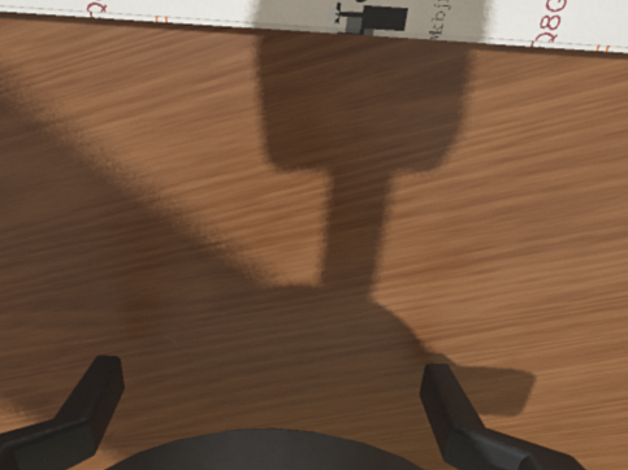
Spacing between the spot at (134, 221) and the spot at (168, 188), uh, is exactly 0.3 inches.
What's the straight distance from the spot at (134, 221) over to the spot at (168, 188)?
Going straight from the spot at (134, 221) to the spot at (168, 188) covers 0.3 inches.
